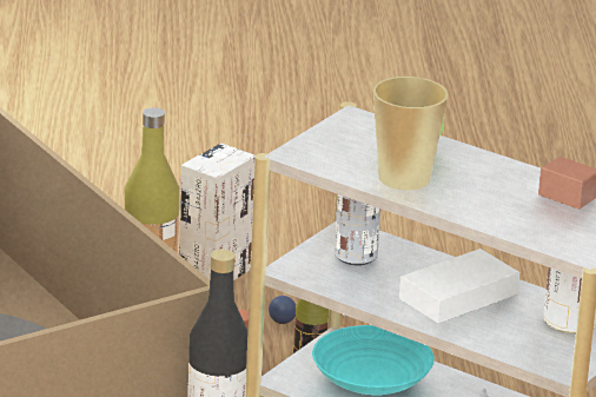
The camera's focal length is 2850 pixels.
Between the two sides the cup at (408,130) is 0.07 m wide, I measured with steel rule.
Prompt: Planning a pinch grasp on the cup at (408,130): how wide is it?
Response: 0.07 m

